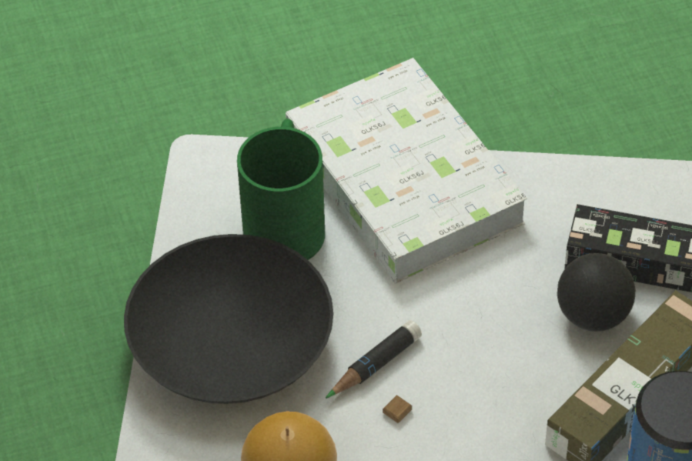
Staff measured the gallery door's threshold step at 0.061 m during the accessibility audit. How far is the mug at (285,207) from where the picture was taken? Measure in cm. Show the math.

True size ≈ 7.1 cm
Opposite edges: (239, 191), (323, 188)
Apparent size = sqrt((323 - 239)^2 + (191 - 188)^2) = 84 px
Focal length ≈ 2160 px
Depth = focal length * true size / apparent size = 2160 * 7.1 / 84 = 182.6 cm
